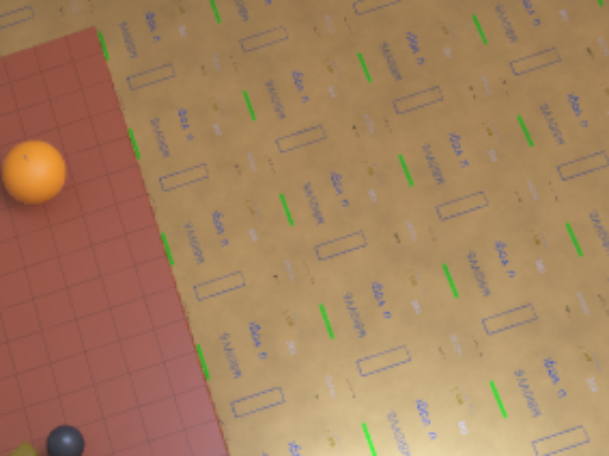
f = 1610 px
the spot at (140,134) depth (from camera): 2.56 meters
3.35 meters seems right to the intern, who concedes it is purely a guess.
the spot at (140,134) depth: 2.56 meters
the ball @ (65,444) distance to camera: 1.63 meters
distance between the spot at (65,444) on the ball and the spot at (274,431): 0.74 meters
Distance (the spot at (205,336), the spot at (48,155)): 0.72 meters
